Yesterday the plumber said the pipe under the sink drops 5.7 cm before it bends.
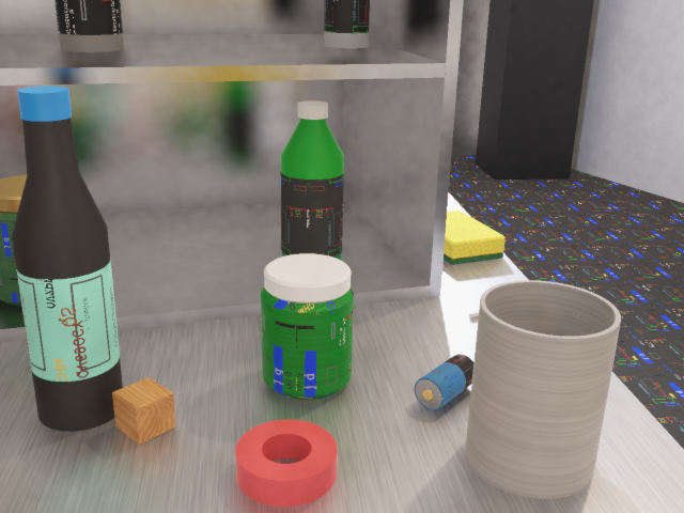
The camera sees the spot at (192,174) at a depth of 94.7 cm.
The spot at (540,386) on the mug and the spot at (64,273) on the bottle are 30.5 cm apart.
